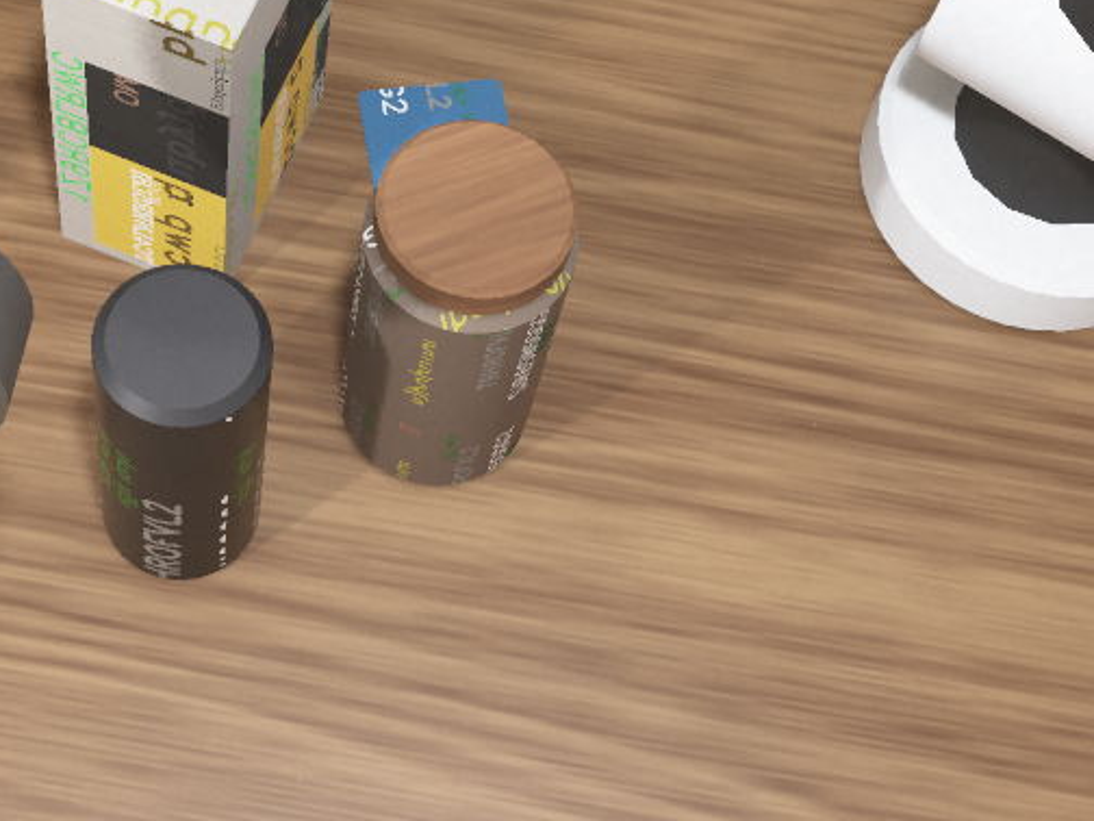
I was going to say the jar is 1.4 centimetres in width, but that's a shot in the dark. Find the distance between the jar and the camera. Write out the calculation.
True span ≈ 6.4 cm
Endpoints: (353, 287), (558, 317)
Apparent span = √((558 - 353)² + (317 - 287)²) = 207 px
Focal length ≈ 2480 px
Depth = focal length × true span / apparent span = 2480 × 6.4 / 207 = 76.7 cm
